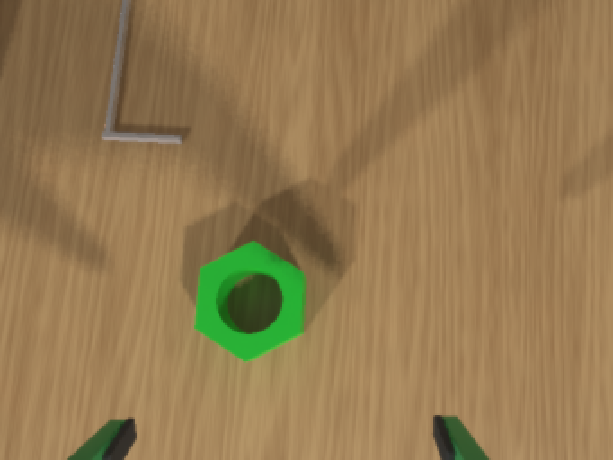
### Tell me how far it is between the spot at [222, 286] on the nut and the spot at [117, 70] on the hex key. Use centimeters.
9.1

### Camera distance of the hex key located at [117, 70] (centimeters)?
19

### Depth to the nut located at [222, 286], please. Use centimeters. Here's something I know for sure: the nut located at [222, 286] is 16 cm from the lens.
16

